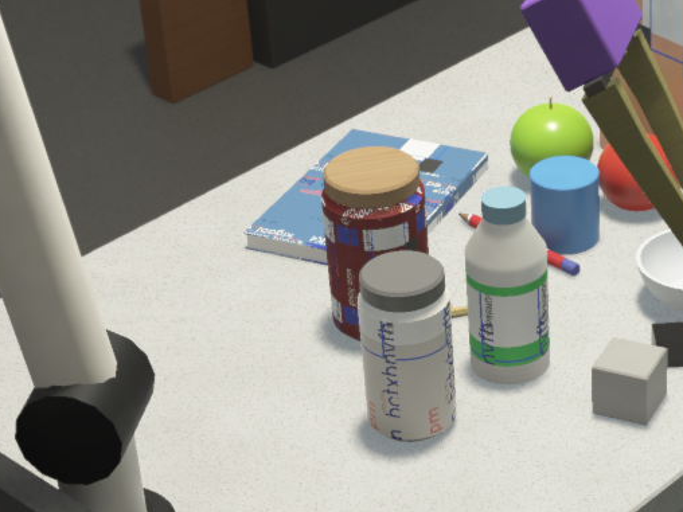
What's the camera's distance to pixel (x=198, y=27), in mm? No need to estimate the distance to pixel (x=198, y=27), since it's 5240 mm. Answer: 5240 mm
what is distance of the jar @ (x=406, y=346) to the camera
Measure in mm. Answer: 1776 mm
